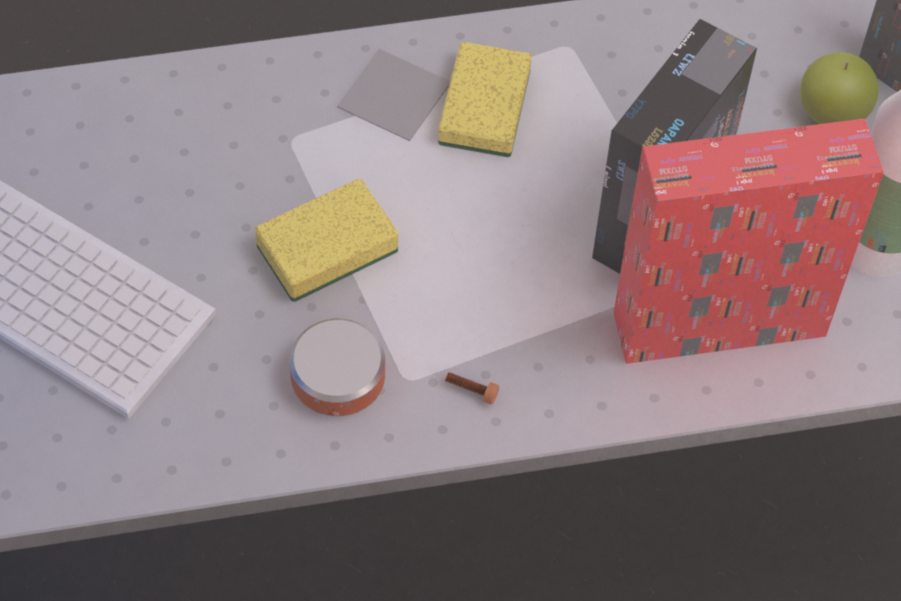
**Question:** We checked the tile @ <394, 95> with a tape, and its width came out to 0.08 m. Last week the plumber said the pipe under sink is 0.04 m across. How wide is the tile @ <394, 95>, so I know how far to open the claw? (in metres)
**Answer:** 0.08

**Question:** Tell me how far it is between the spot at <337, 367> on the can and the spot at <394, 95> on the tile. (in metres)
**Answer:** 0.33

